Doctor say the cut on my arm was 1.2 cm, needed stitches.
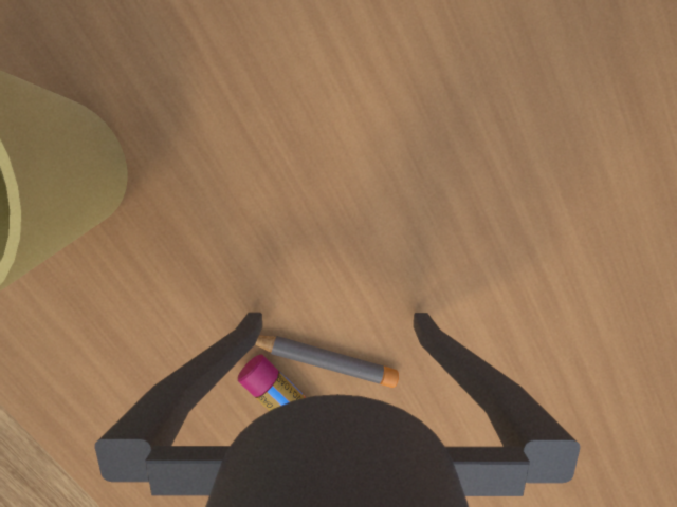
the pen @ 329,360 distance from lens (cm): 18.9
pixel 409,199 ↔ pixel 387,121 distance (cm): 3.6
